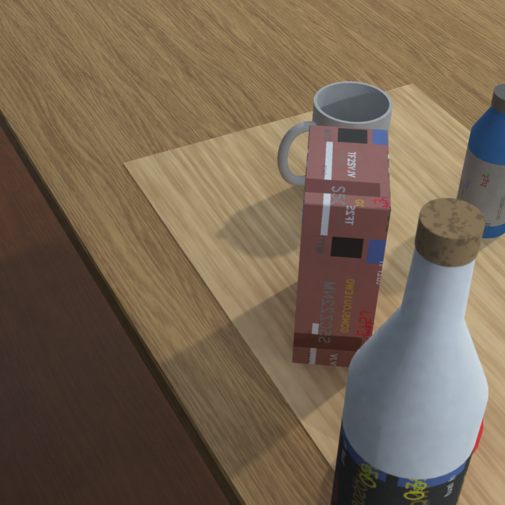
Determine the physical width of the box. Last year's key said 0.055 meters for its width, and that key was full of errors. roughly 0.061 meters
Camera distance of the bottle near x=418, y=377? Around 0.456 meters.
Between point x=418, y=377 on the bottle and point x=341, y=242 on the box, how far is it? Approximately 0.215 meters.
